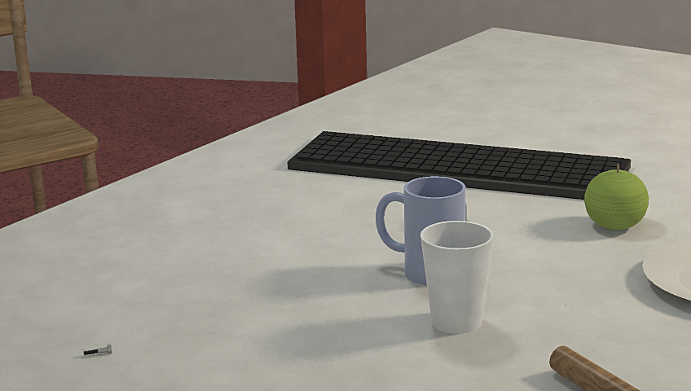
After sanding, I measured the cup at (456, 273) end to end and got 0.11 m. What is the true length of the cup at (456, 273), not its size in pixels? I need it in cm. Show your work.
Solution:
Real span: about 11.0 cm (as stated)
No estimate is needed, so the answer is 11.0 cm.
